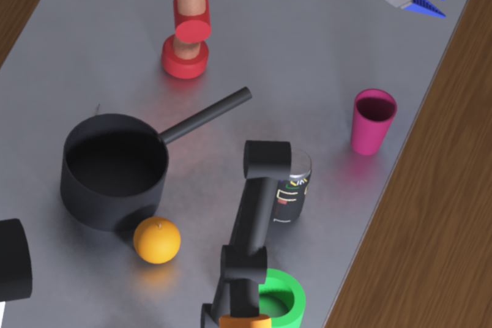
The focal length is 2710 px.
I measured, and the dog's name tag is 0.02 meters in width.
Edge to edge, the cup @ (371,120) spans 0.06 meters.
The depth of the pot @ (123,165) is 4.42 meters.
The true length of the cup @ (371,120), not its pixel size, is 0.11 meters.
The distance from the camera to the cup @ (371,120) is 4.49 meters.
